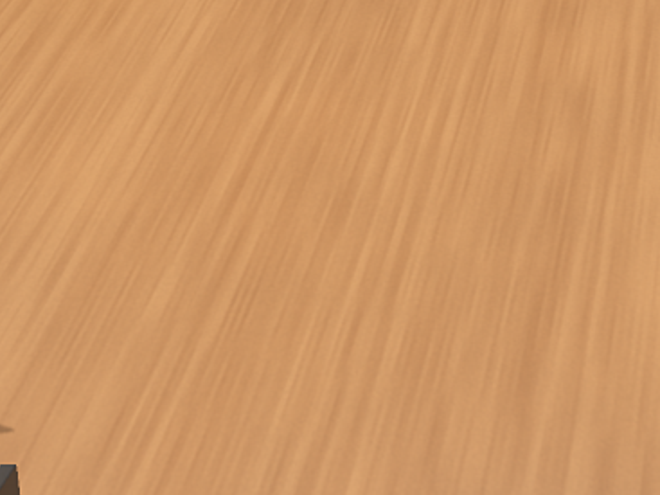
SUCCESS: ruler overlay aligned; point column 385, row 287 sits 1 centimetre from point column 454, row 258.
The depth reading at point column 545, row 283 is 11.5 centimetres.
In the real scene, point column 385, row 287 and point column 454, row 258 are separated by 1 centimetre, point to point.
